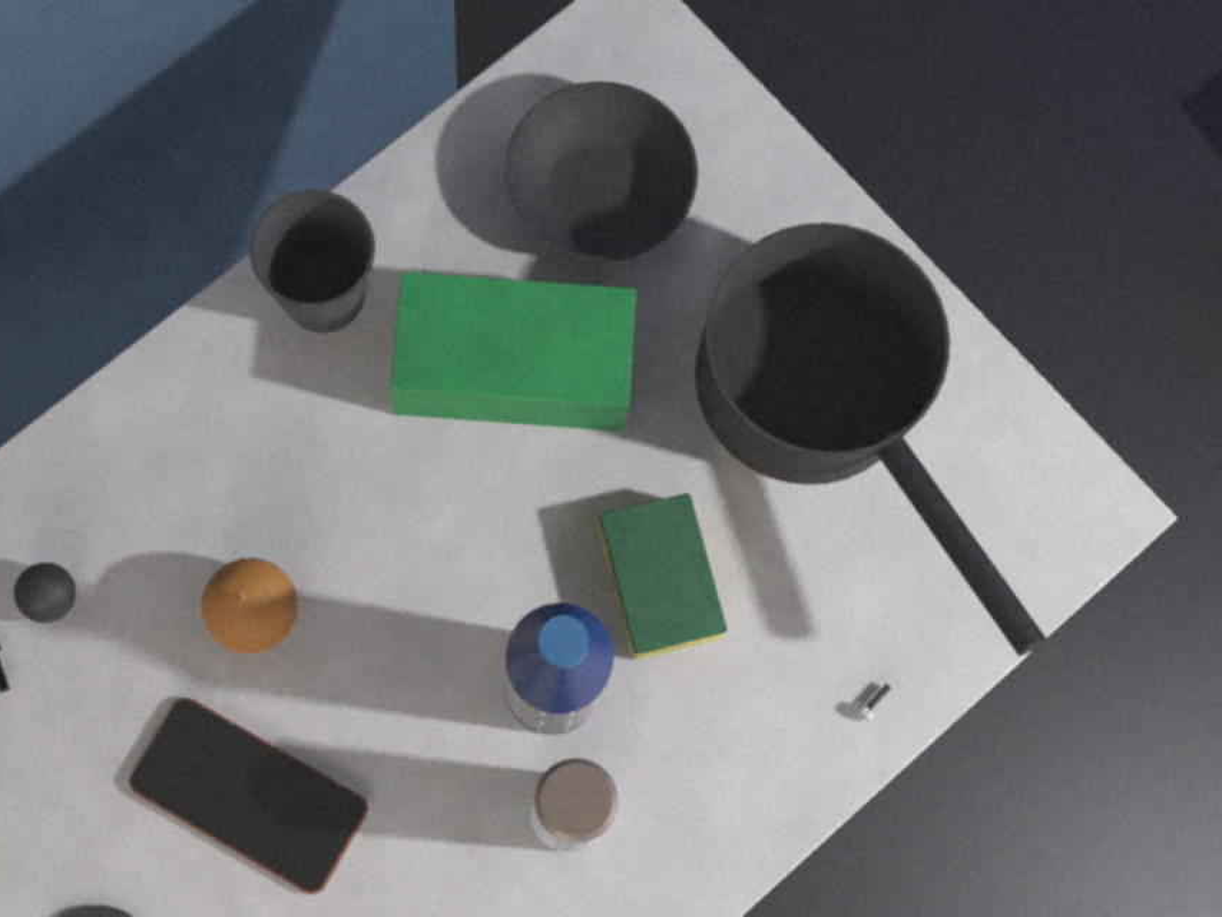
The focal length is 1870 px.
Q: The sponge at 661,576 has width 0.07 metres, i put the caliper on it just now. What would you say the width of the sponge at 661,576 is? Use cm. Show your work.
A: Actual size ≈ 7.0 cm (given)
No estimate is needed, so the answer is 7.0 cm.
